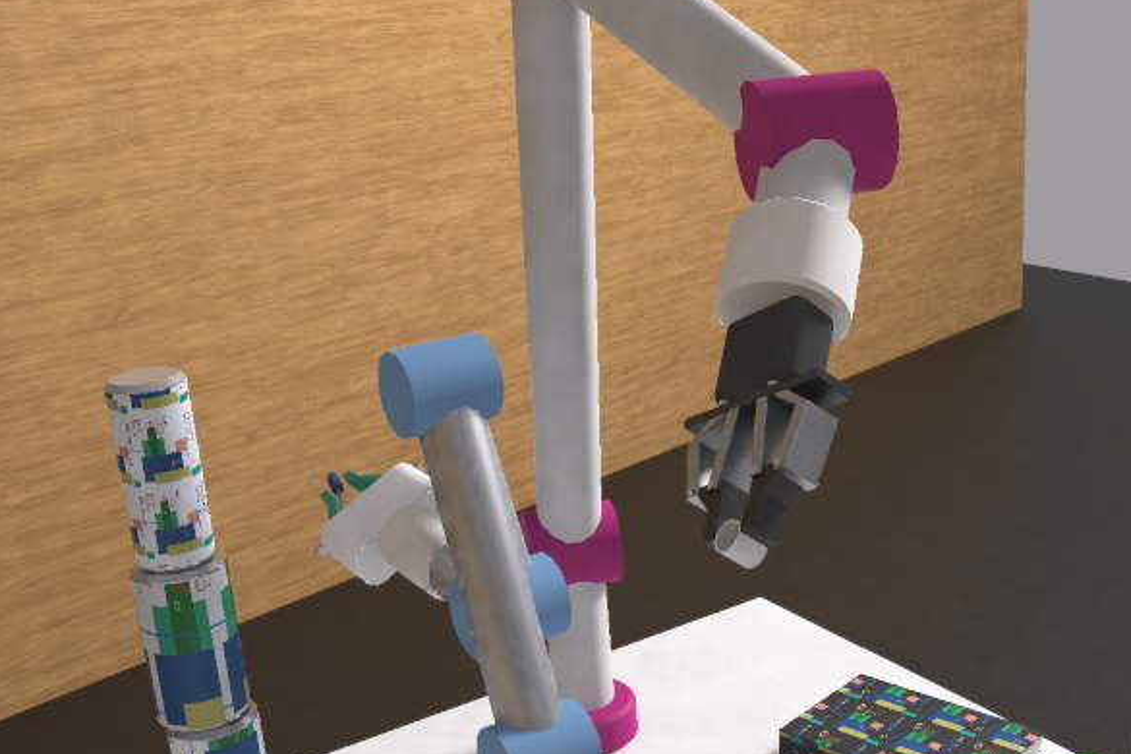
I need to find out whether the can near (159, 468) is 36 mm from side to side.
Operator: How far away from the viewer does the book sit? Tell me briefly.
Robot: Looks like 1154 mm.
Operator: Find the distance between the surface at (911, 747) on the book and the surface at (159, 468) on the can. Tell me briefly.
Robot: About 597 mm, straight-line.
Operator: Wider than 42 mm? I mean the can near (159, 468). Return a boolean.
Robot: True
